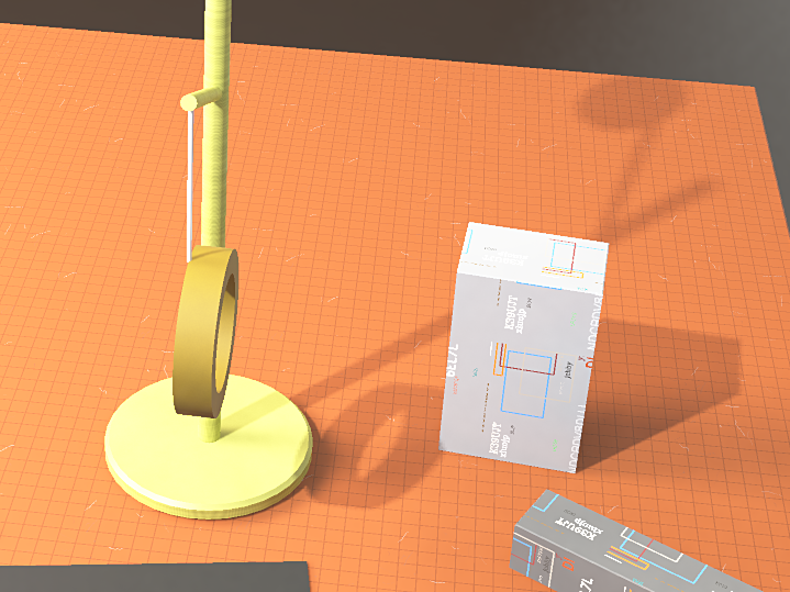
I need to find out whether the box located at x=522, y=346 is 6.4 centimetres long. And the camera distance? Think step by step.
True size ≈ 17.2 cm
Edges: (502, 461), (537, 233)
Size in the image = sqrt((537 - 502)^2 + (461 - 233)^2) = 231 px
Focal length ≈ 1820 px
Depth = focal length * true size / size in the image = 1820 * 17.2 / 231 = 135.5 cm
